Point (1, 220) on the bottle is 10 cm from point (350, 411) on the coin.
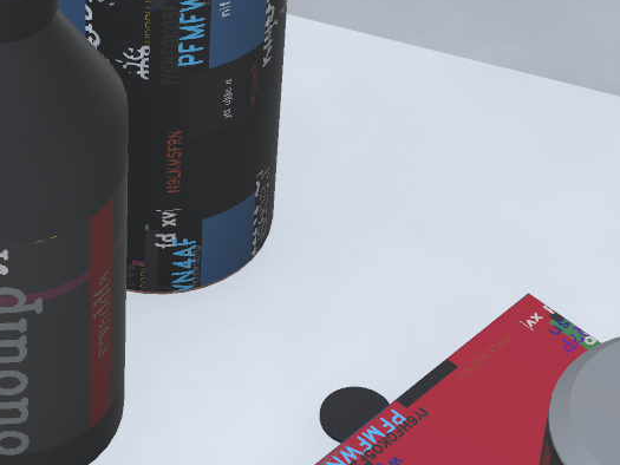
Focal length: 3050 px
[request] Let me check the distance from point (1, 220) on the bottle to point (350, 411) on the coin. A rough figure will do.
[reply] 10 cm, as you mentioned.
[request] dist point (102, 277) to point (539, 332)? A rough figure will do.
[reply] 9 cm
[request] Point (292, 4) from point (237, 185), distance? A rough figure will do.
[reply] It comes to 77 cm.
